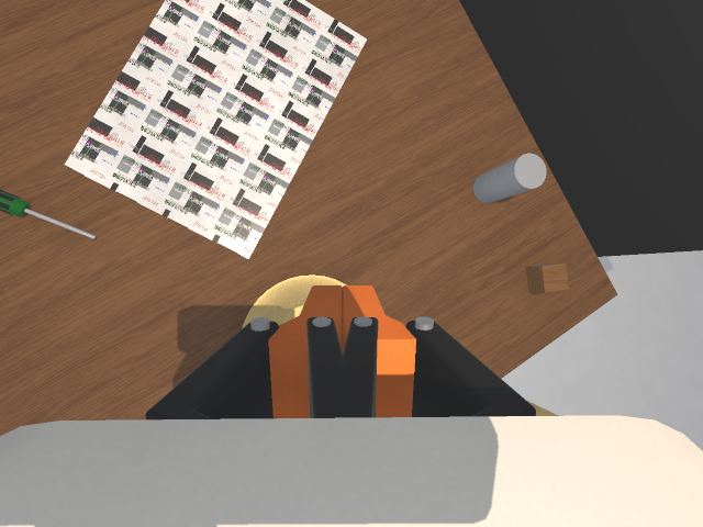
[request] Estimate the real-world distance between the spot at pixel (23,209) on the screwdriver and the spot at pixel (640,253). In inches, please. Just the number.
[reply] 32.2
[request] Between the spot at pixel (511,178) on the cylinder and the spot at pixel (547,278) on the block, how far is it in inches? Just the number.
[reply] 5.5
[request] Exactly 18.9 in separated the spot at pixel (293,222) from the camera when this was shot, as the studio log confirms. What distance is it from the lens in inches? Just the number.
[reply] 18.9
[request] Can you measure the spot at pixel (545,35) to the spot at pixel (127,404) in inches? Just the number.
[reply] 28.2
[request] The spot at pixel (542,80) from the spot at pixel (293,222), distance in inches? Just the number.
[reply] 18.3
